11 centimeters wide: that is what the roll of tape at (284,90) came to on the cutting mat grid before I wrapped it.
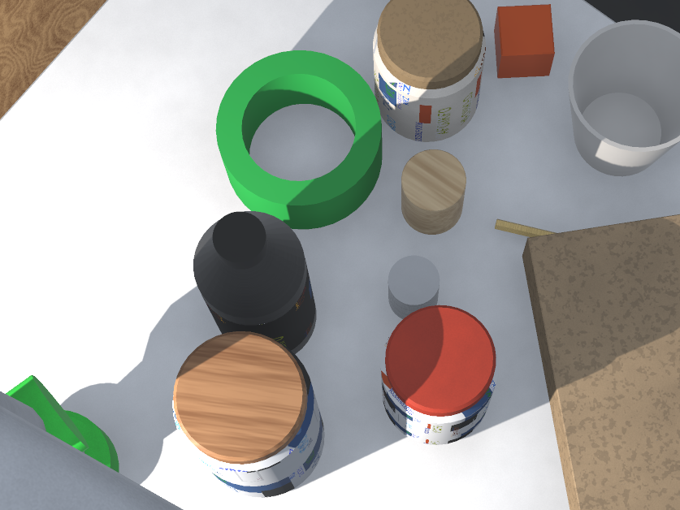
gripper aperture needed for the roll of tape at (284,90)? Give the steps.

Actual size ≈ 11.0 cm (from the question)
So the width is 11.0 cm.
